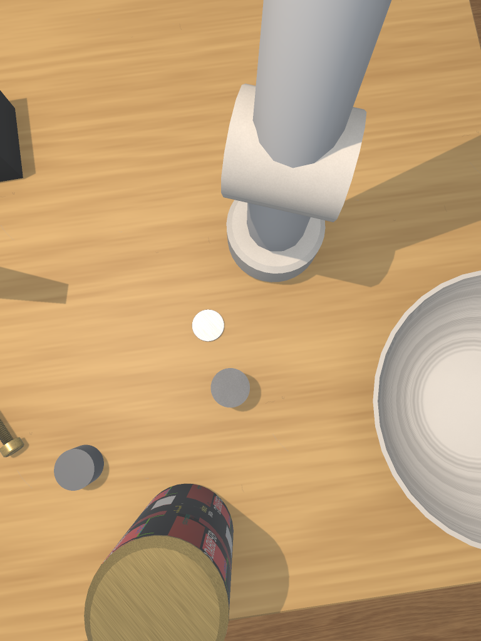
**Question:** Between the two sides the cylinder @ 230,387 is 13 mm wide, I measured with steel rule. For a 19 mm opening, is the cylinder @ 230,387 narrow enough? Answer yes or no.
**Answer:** Yes.

